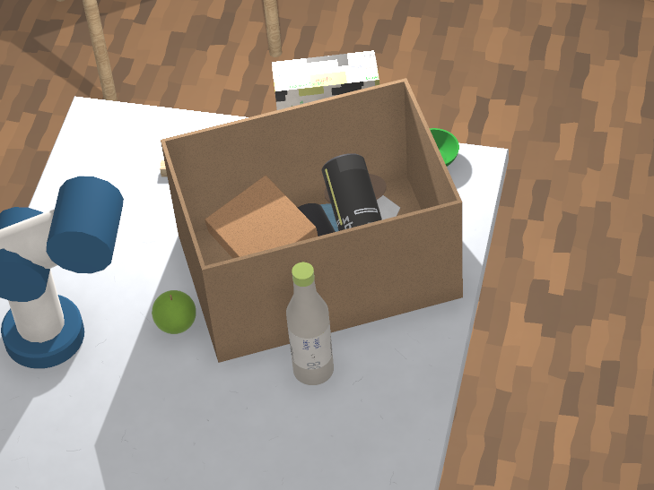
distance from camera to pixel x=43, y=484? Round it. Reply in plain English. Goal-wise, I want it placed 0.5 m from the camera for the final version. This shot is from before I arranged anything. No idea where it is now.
Somewhere near 2.6 m.
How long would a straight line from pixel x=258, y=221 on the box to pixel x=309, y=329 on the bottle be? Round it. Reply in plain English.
About 0.2 m, straight-line.
